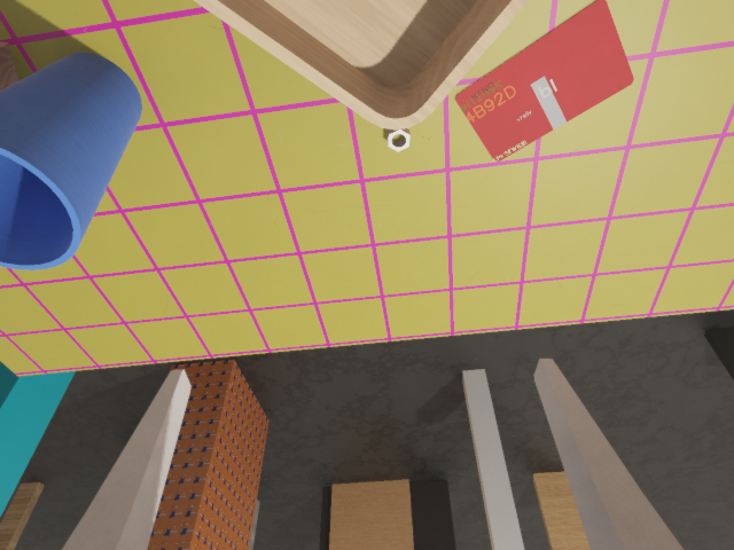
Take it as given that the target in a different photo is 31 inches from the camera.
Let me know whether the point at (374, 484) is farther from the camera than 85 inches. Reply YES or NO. YES
